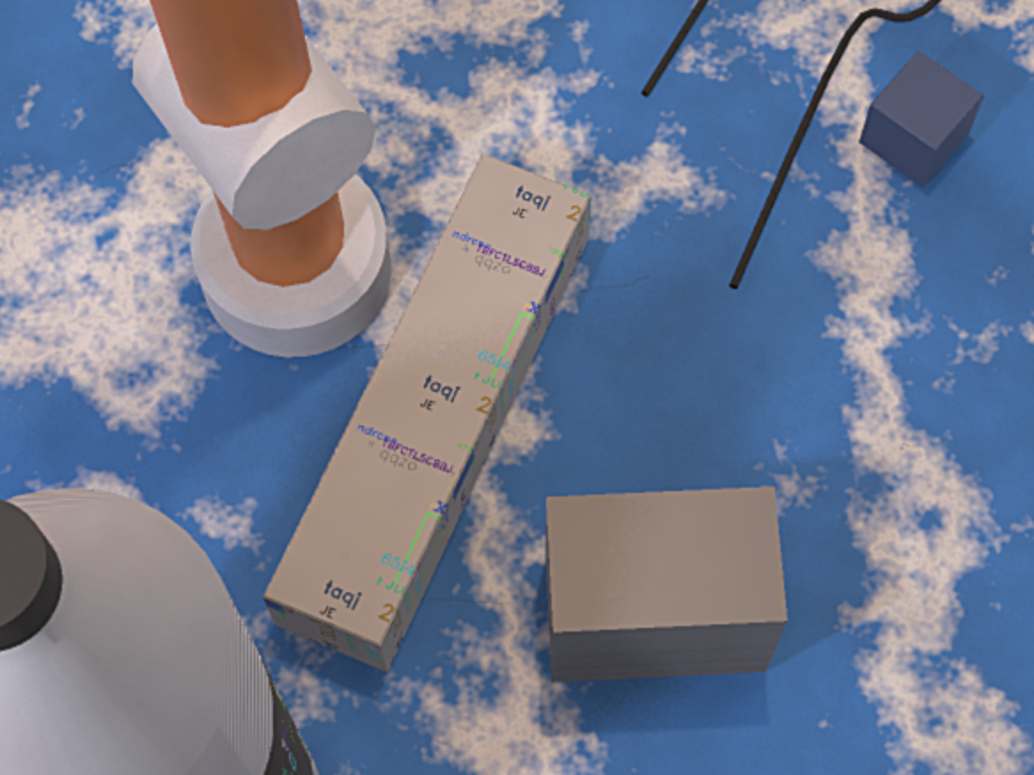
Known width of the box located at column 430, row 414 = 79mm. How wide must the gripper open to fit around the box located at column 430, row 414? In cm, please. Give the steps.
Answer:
Real span ≈ 7.9 cm (as stated)
So the width is 7.9 cm.
